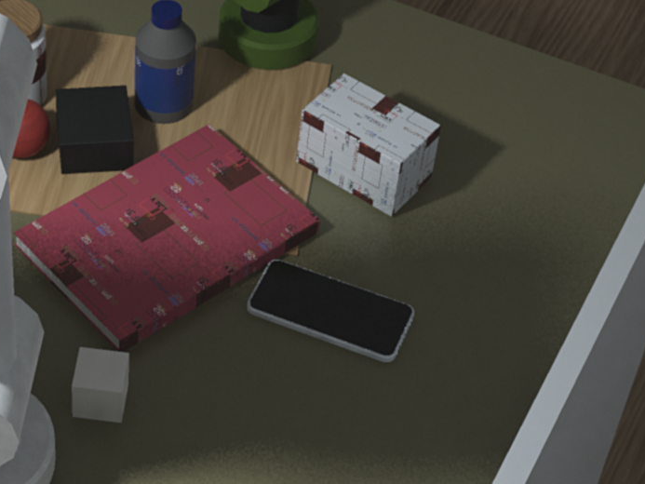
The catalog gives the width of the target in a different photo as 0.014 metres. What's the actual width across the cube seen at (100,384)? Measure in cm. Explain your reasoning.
Distance ≈ 148.2 cm
Opposite edges: (73, 381), (127, 388)
Size in pixels = √((127 - 73)² + (388 - 381)²) = 54 px
Focal length ≈ 1750 px
Actual size = distance · size in pixels / focal length = 148.2 · 54 / 1750 = 4.6 cm
